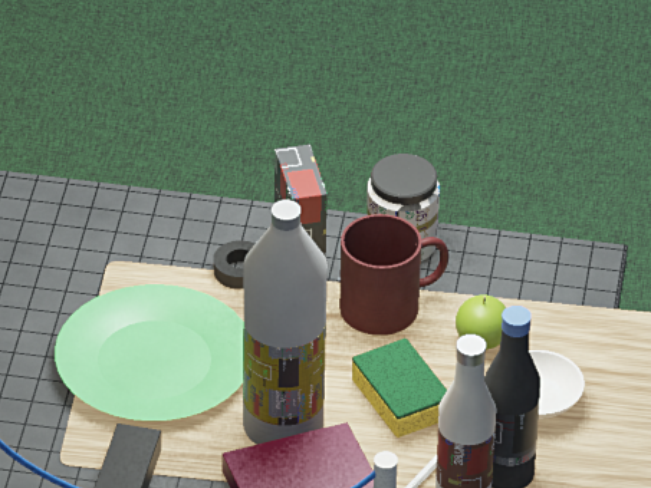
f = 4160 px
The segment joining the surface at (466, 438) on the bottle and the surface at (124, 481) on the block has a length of 0.4 m.
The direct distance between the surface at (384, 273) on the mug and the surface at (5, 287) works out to 0.4 m.
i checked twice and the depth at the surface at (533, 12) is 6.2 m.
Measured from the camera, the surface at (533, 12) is 6.2 m away.
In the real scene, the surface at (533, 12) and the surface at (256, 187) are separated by 0.6 m, point to point.
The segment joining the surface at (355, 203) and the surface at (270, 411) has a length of 1.4 m.
